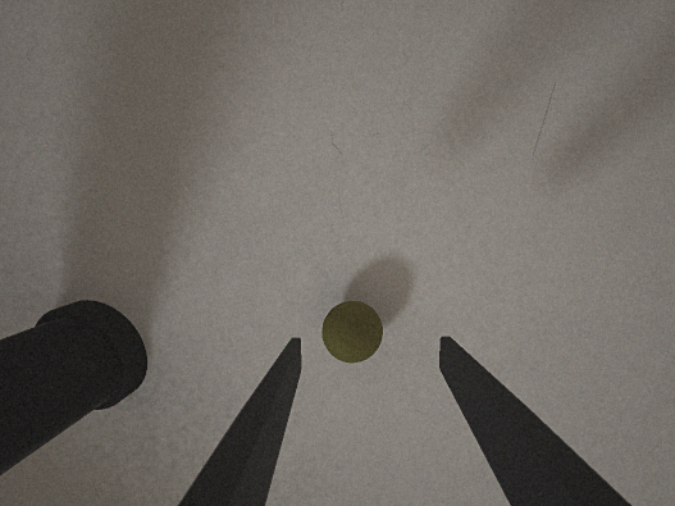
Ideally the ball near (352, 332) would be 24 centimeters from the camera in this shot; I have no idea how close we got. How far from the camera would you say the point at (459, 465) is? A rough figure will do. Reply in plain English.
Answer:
Around 24 centimeters.
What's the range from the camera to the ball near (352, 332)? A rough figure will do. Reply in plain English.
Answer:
19 centimeters.
